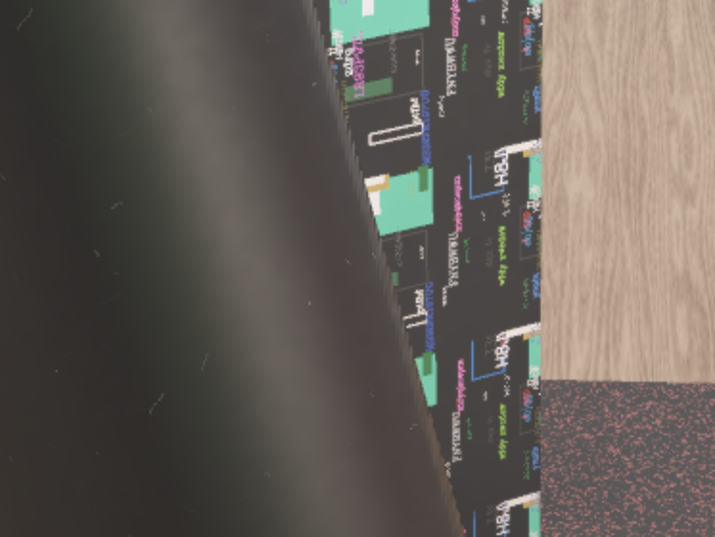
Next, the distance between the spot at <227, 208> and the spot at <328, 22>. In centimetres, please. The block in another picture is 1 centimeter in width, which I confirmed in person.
Roughly 34.4 centimeters

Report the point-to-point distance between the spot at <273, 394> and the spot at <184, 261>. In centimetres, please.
Roughly 2.4 centimeters

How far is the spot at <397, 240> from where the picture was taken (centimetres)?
Roughly 68.2 centimeters

